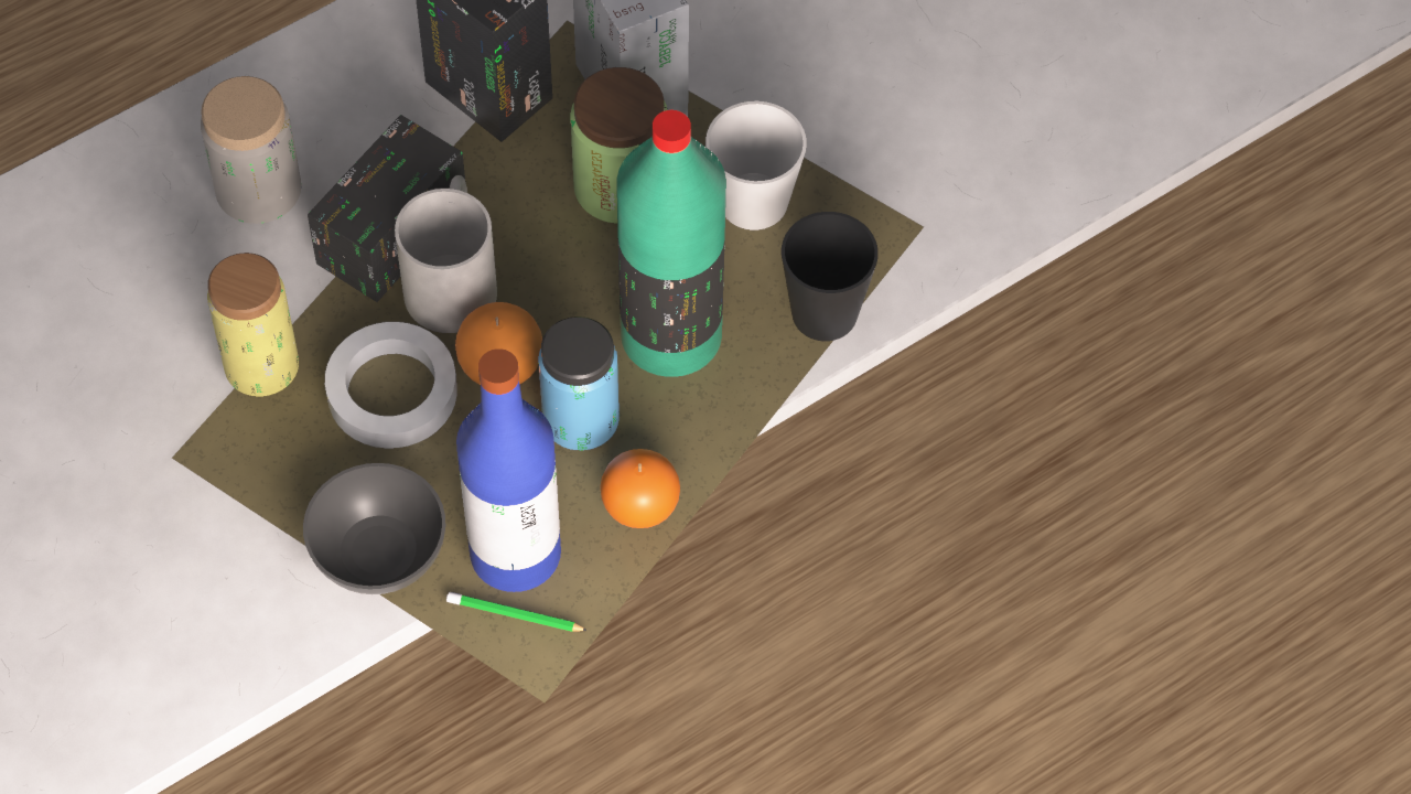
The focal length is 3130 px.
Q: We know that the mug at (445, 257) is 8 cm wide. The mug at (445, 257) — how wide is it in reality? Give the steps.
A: Physical size = 8.0 cm (your figure)
No estimate is needed, so the answer is 8.0 cm.
